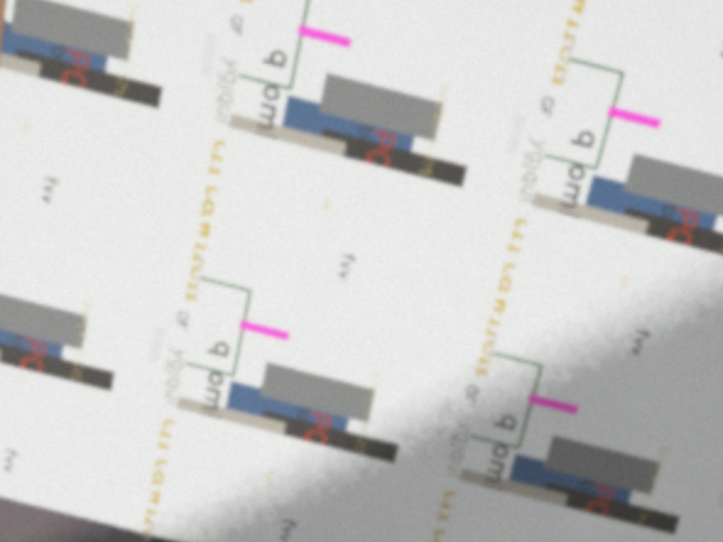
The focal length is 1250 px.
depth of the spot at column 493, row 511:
0.22 metres
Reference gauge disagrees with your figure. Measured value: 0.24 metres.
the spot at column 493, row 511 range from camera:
0.24 metres
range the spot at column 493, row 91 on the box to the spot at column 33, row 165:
0.09 metres
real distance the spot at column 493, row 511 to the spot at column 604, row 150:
0.07 metres
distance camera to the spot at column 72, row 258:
0.24 metres
